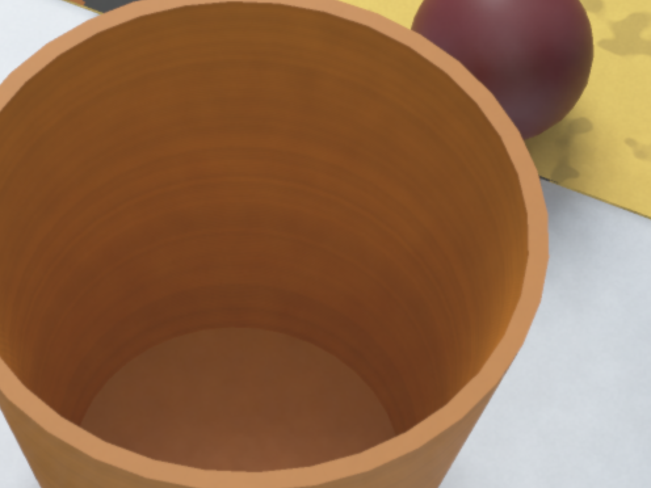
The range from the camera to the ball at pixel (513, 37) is 442 millimetres.
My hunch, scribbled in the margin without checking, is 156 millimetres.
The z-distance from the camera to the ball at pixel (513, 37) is 442 millimetres.
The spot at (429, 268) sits 403 millimetres from the camera.
